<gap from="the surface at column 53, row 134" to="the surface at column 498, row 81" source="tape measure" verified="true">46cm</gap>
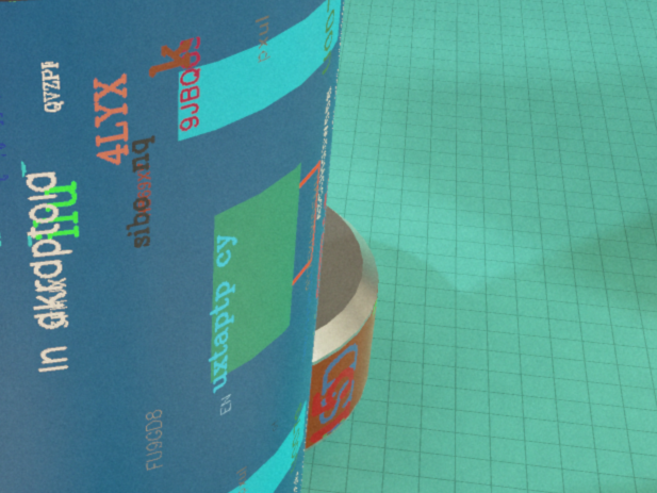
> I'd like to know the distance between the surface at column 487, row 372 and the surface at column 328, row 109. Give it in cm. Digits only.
23.1
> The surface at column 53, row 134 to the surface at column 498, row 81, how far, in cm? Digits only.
46
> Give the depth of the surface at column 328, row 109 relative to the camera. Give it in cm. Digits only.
23.4
